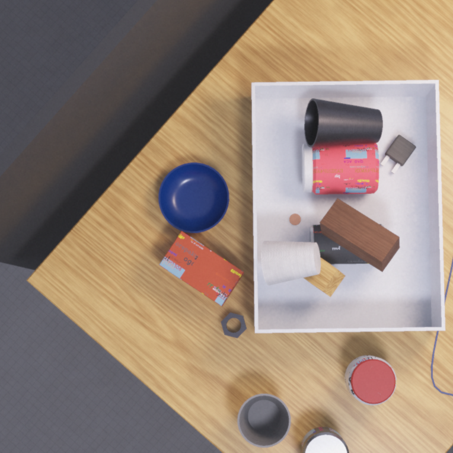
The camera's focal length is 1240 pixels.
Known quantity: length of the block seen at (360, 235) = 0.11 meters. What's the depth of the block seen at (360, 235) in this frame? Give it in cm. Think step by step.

Actual size ≈ 11.0 cm (from the question)
Opposite edges: (326, 213), (393, 256)
Size in the image = √((393 - 326)² + (256 - 213)²) = 80 px
Depth = focal length · actual size / size in the image = 1240 · 11.0 / 80 = 170.5 cm
